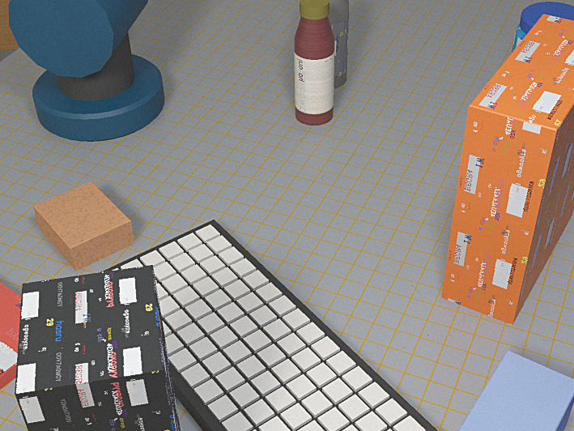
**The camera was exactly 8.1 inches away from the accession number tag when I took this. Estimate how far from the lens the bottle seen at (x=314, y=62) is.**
About 34 inches

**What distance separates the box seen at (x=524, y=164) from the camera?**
About 23.1 inches

